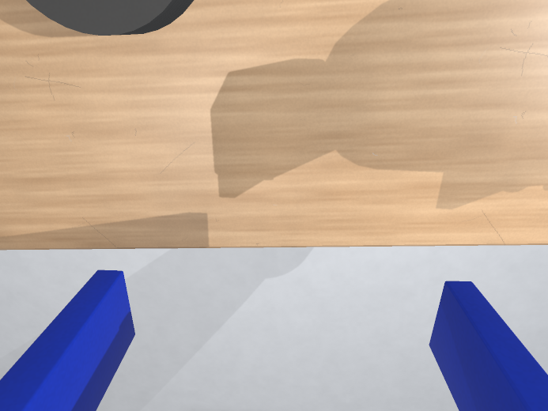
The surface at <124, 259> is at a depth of 1175 millimetres.
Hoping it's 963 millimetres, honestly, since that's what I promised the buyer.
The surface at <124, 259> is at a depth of 1175 millimetres.
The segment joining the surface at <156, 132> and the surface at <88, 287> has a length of 74 millimetres.
